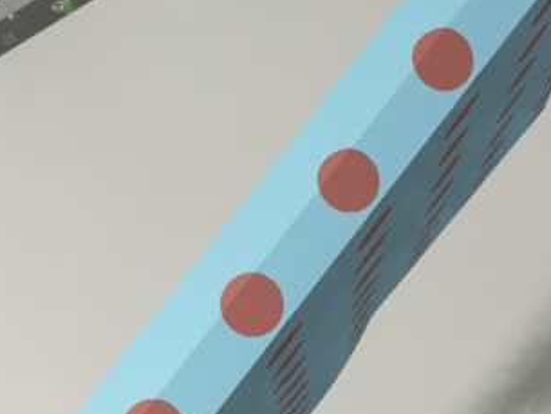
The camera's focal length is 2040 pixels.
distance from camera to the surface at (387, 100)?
42.8 centimeters
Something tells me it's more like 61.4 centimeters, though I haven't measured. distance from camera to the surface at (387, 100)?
42.8 centimeters
